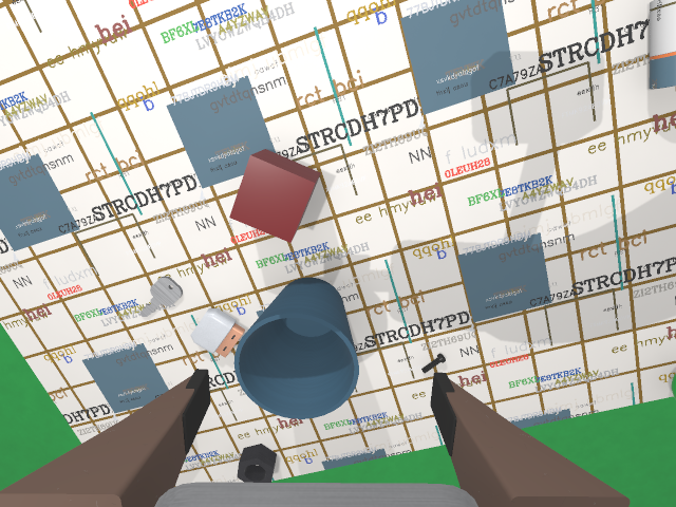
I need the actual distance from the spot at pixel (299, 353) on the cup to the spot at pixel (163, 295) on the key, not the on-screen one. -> 12.1 cm
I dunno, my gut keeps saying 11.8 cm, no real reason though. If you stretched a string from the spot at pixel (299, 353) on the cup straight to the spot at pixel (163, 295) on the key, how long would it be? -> 12.1 cm
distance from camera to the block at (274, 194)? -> 25.2 cm
